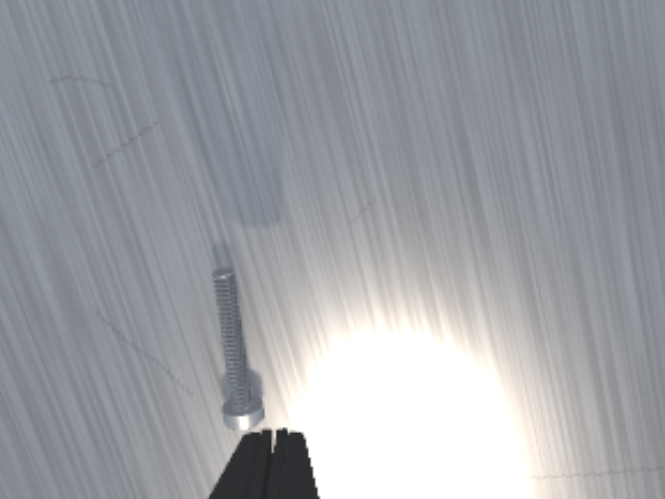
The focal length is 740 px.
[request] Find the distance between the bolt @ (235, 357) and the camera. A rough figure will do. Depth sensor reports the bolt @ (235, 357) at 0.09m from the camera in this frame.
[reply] 0.09m
